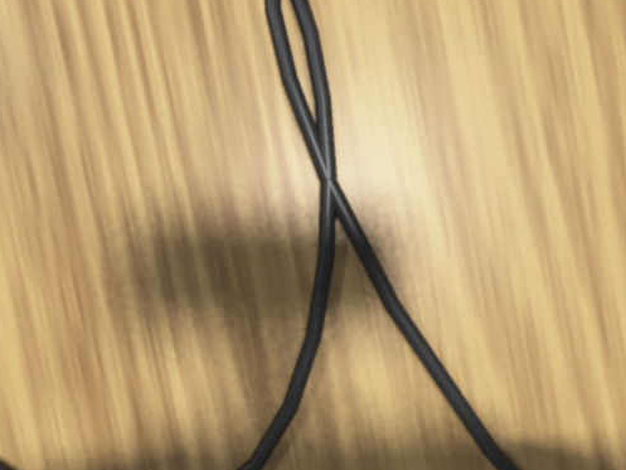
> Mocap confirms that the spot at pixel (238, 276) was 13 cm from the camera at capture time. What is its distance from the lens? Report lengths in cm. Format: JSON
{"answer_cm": 13}
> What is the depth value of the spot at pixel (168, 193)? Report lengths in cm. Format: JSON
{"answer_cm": 13}
